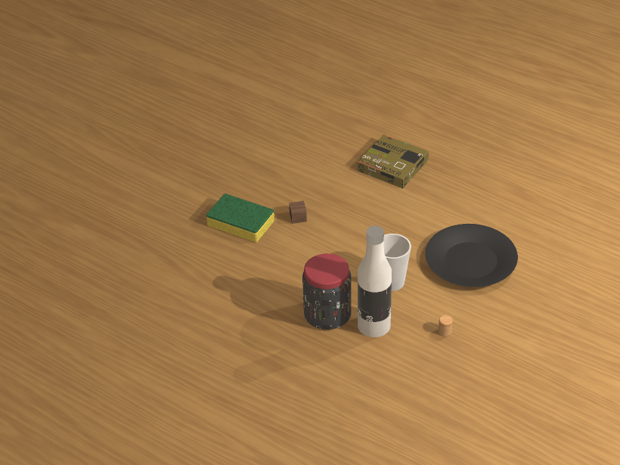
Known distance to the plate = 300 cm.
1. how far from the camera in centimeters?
300 cm
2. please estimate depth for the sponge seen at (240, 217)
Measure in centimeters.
Roughly 304 cm
